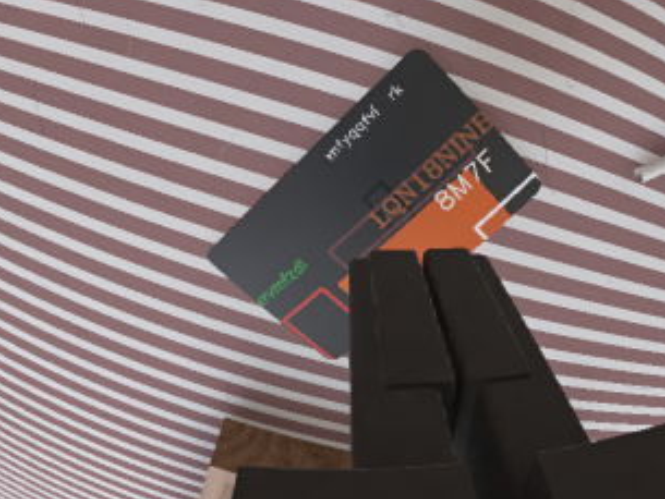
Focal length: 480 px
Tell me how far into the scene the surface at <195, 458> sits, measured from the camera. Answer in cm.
Estimated at 18.5 cm.
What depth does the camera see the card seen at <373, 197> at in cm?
Estimated at 13 cm.
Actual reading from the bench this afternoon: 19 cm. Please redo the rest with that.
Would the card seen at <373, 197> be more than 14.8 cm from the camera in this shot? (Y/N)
Y.
